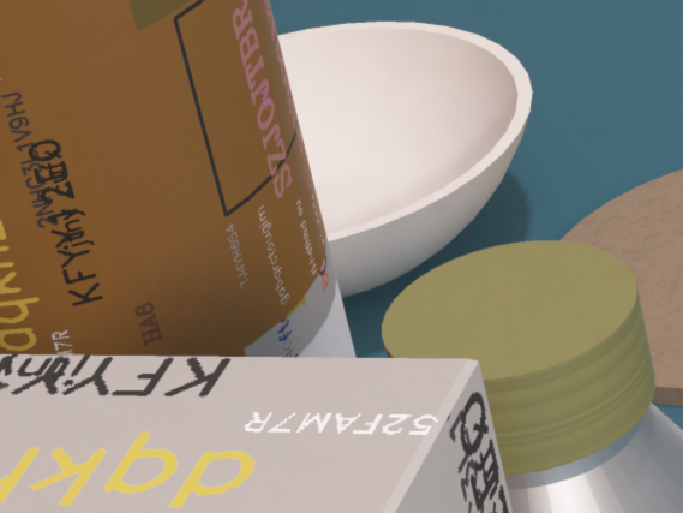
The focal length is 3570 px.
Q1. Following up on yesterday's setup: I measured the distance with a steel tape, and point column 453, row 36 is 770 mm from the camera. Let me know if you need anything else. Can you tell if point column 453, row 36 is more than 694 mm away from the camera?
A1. Yes

